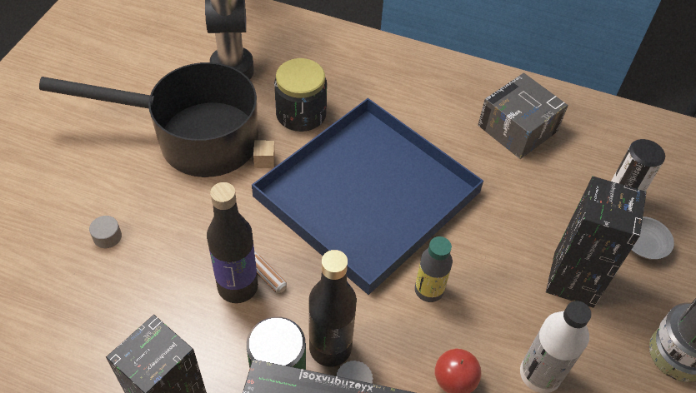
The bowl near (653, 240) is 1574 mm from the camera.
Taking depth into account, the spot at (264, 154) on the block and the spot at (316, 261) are 271 mm apart.
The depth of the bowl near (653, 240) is 1574 mm.
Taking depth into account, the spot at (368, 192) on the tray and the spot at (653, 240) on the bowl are 610 mm apart.
